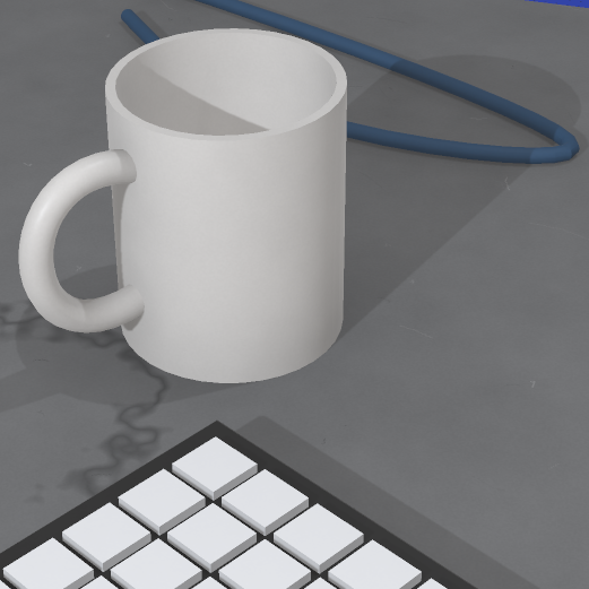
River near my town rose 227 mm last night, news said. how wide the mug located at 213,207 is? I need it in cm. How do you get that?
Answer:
Depth: about 49.2 cm
Edge pixels: (34, 202), (344, 207)
Size in the image = sqrt((344 - 34)^2 + (207 - 202)^2) = 310 px
Focal length: about 1720 px
Physical size = depth * size in the image / focal length = 49.2 * 310 / 1720 = 8.9 cm
